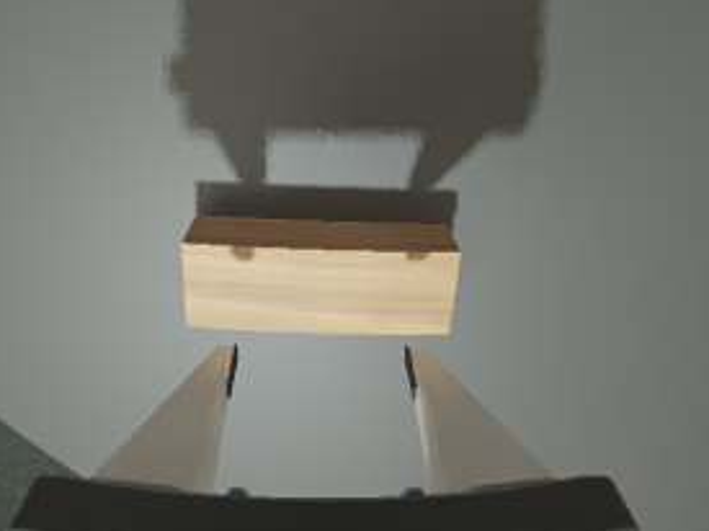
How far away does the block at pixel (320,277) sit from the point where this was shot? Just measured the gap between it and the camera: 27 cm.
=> 27 cm
